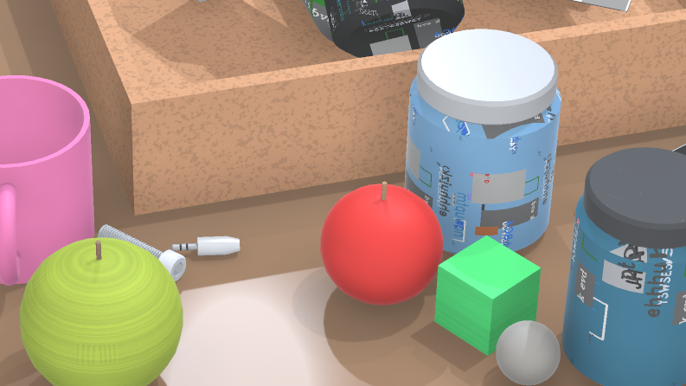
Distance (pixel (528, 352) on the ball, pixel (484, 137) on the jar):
119 mm
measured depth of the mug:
1102 mm
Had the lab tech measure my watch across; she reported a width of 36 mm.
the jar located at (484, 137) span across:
78 mm
